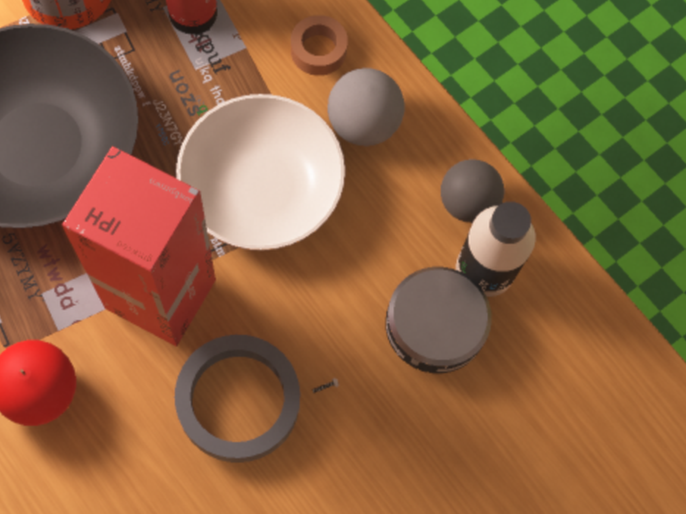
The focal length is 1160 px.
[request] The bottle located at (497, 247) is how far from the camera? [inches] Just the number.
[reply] 35.8
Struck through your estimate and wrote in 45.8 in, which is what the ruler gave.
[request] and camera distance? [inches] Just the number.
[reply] 45.8
